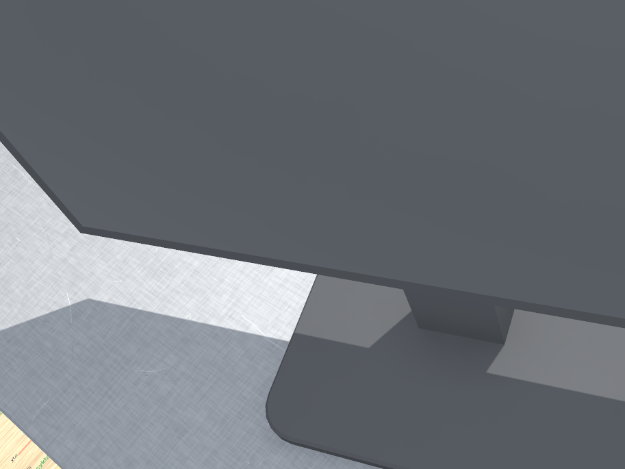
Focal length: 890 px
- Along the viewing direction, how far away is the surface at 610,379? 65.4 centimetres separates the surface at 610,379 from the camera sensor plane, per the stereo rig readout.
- 65.4 centimetres
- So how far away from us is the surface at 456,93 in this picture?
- 44.5 centimetres
